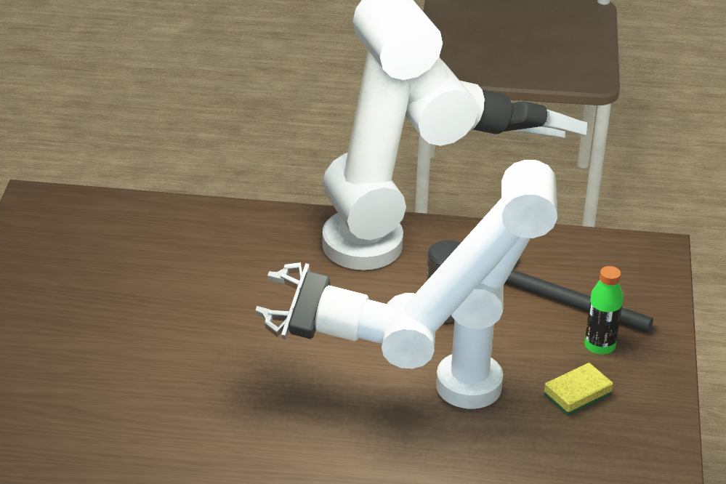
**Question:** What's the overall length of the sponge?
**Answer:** about 0.09 m

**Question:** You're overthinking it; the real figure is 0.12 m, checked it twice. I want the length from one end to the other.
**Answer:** 0.12 m

